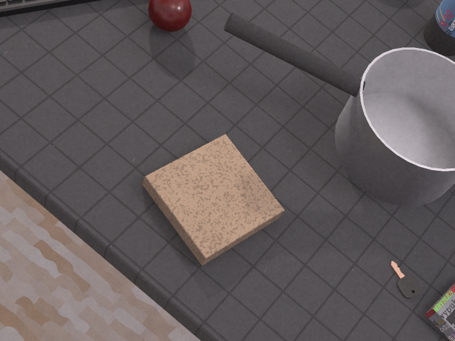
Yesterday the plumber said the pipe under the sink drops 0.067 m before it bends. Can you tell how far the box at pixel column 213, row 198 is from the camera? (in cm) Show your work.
Real span ≈ 11.4 cm
Edge pixels: (172, 226), (252, 167)
Span in pixels = √((252 - 172)² + (226 - 167)²) = 99 px
Focal length ≈ 850 px
Distance = focal length · real span / span in pixels = 850 · 11.4 / 99 = 97.9 cm
